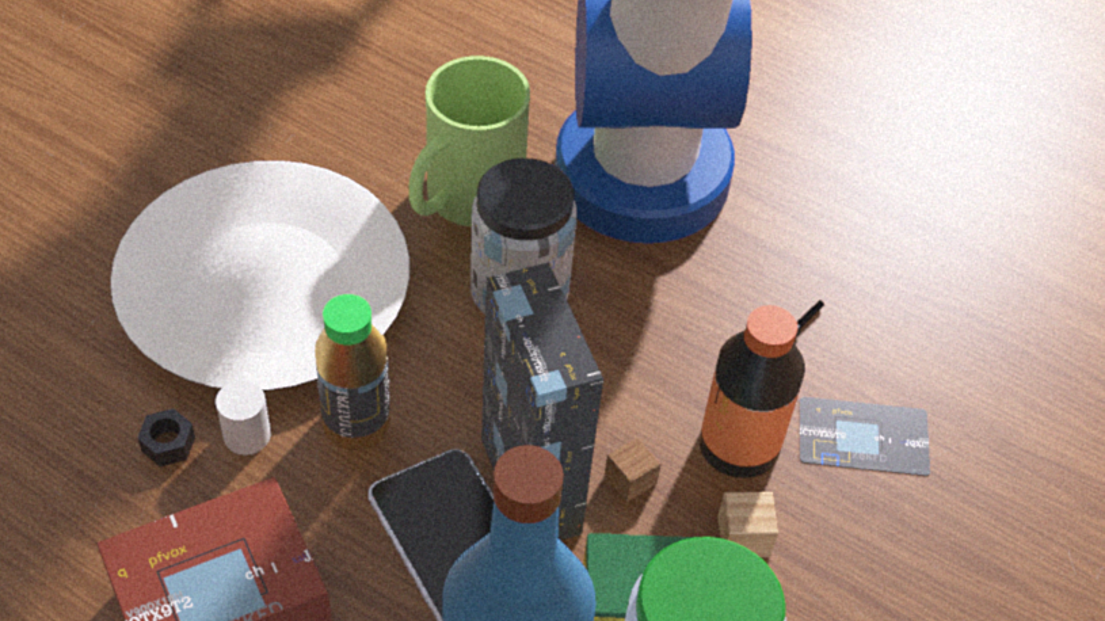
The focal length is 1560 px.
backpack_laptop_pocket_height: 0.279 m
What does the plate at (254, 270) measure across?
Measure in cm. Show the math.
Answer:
Depth ≈ 110.8 cm
Edges: (111, 275), (408, 275)
Size in the image = 408 − 111 = 297 px
True size = depth × size in the image ÷ focal length = 110.8 × 297 ÷ 1560 = 21.1 cm
